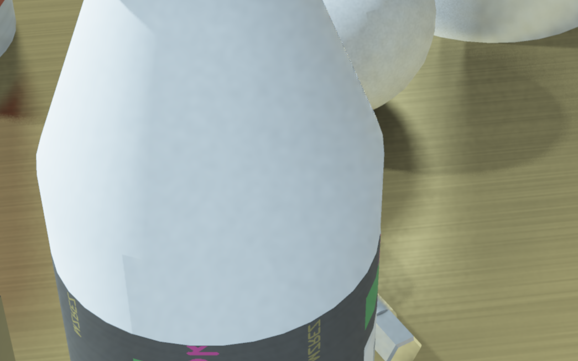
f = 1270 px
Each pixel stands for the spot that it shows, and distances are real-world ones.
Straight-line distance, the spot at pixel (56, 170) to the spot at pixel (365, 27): 7 inches.
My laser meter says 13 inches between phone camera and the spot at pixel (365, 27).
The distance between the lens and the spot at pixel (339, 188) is 7 inches.
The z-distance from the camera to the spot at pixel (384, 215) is 13 inches.
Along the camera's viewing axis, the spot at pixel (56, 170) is 7 inches out.
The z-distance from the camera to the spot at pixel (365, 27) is 13 inches.
